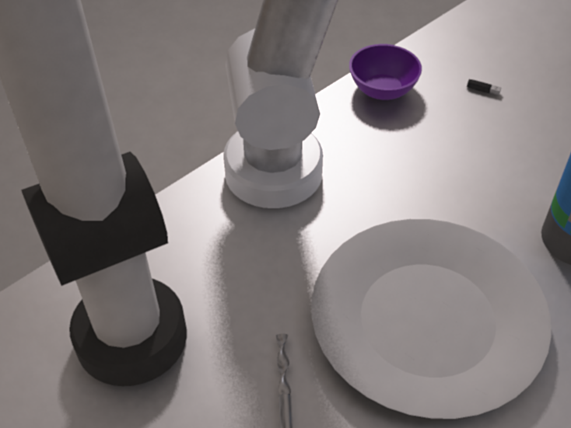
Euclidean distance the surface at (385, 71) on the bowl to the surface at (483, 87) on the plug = 12.3 cm.
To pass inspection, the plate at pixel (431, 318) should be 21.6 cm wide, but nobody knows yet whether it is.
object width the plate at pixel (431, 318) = 22.2 cm.
